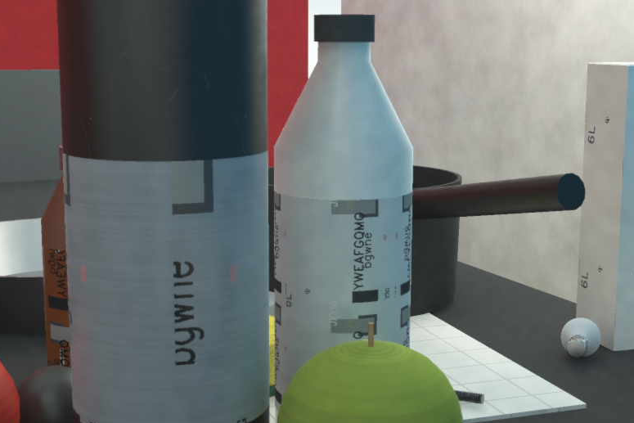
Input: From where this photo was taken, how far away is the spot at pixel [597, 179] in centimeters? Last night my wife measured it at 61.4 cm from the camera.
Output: 61.4
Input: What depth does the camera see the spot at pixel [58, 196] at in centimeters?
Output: 52.6
